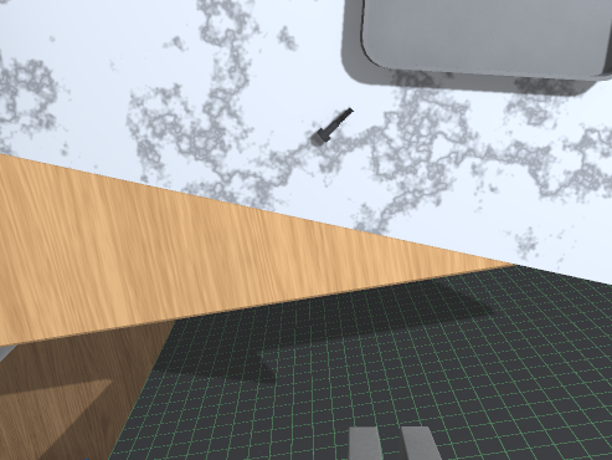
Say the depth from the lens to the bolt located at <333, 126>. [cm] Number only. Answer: 31
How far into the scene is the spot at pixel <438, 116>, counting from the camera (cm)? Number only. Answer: 32
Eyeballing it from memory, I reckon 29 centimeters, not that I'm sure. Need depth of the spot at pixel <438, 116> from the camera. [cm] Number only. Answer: 32
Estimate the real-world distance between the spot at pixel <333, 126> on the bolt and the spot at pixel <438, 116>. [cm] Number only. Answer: 6
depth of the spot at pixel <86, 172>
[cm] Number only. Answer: 32
